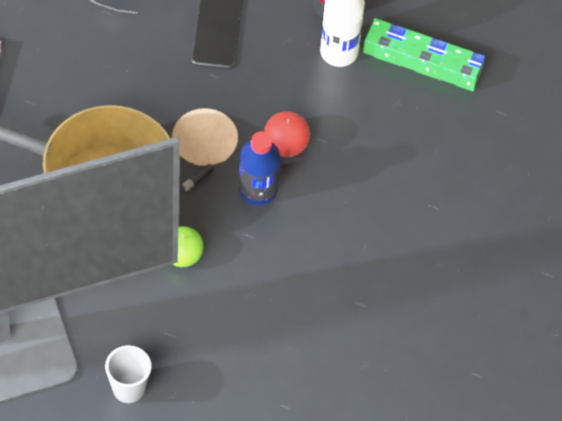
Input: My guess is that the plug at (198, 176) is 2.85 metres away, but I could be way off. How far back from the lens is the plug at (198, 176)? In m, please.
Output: 3.91 metres
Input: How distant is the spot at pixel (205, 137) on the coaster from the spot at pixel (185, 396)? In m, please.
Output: 0.45 metres
